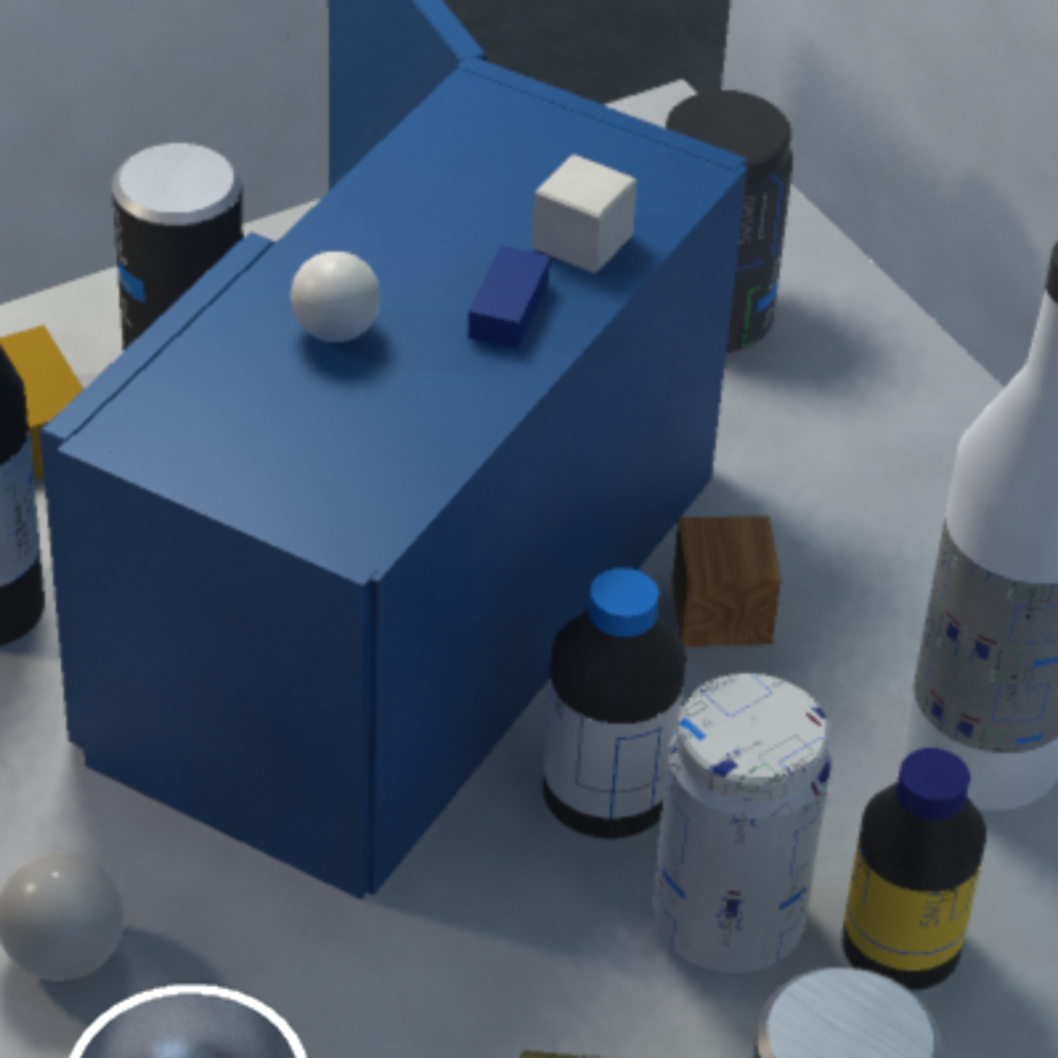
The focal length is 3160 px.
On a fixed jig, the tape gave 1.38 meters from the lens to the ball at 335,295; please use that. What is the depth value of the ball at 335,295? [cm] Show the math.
Distance ≈ 138.0 cm (given)
No estimate is needed, so the answer is 138.0 cm.
